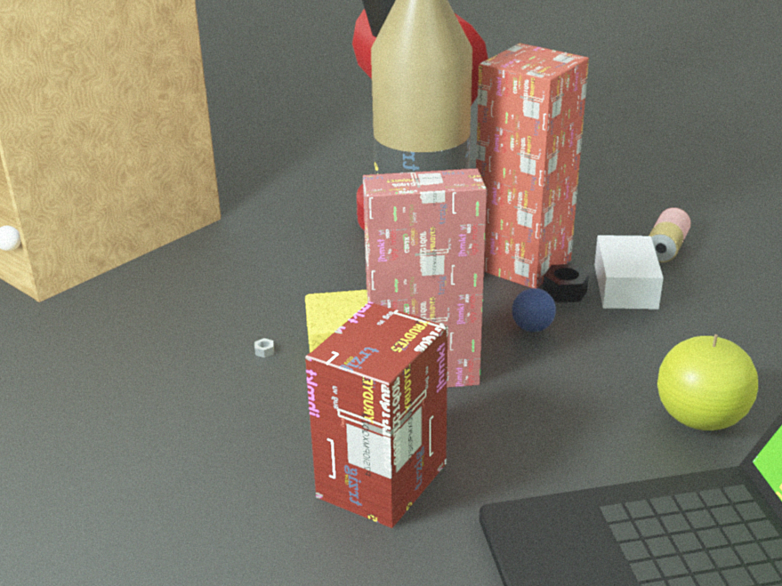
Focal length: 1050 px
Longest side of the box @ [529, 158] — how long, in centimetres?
22.3 cm.
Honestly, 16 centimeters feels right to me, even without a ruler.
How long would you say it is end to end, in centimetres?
22.3 cm.
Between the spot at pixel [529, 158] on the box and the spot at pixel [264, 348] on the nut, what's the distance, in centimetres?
29.5 cm.
